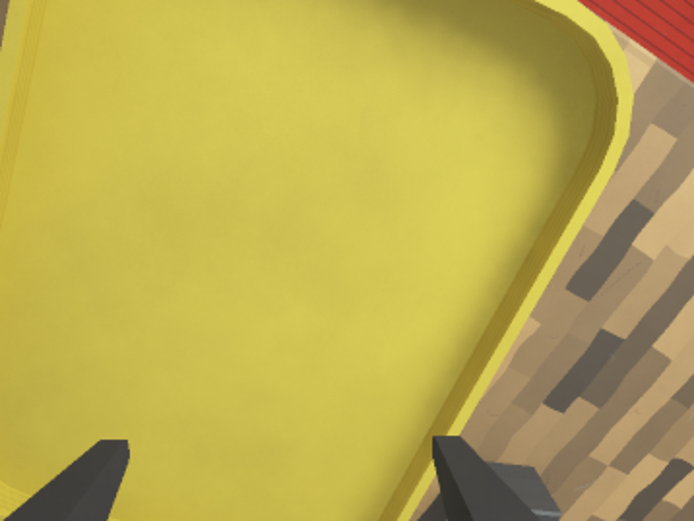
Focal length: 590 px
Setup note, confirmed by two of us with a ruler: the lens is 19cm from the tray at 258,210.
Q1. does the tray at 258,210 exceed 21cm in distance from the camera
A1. No

